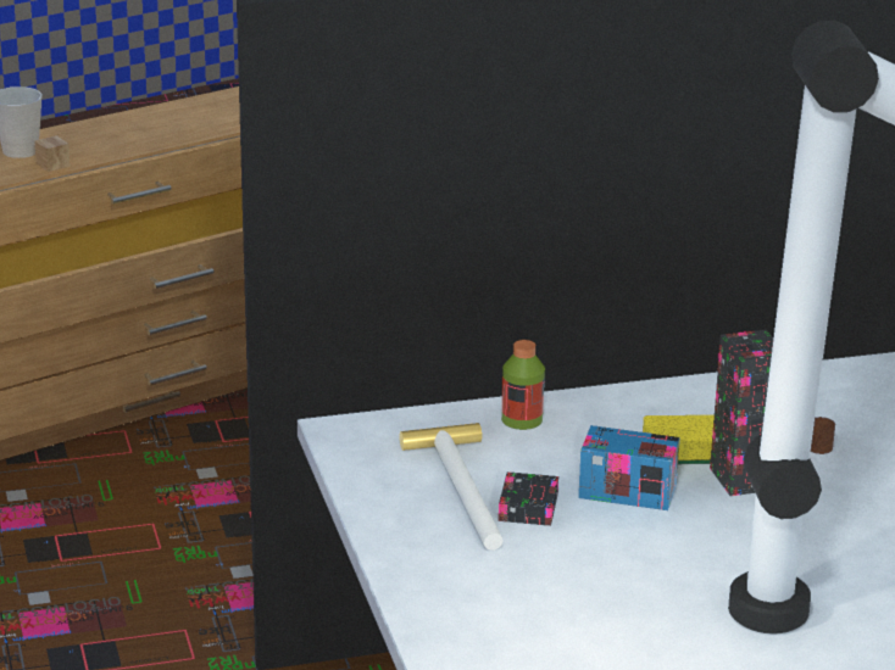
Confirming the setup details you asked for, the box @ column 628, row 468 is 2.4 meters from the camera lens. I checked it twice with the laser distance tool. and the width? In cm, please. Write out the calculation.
Depth ≈ 240.0 cm, as given
Edge pixels: (580, 461), (676, 474)
Apparent size = √((676 - 580)² + (474 - 461)²) = 97 px
Focal length ≈ 2390 px
Physical size = depth × apparent size / focal length = 240.0 × 97 / 2390 = 9.7 cm
